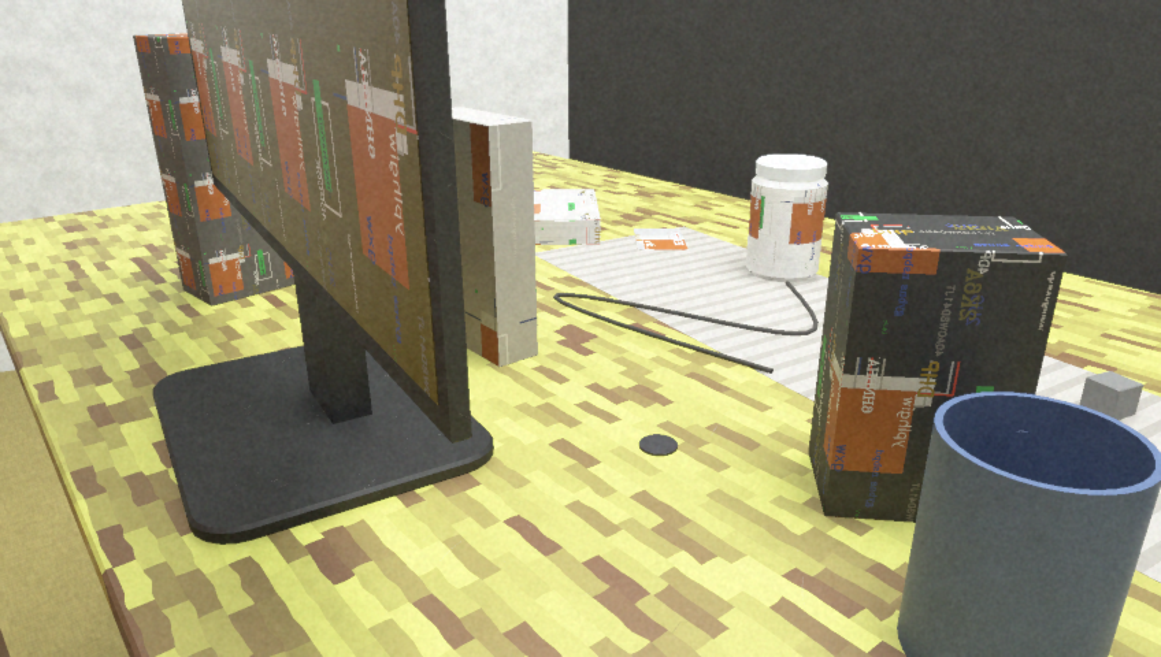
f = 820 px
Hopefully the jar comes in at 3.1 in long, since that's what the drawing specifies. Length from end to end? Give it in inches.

About 4.6 in

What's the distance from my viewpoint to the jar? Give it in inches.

About 29.6 in

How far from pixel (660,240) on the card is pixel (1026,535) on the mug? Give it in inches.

About 25.9 in

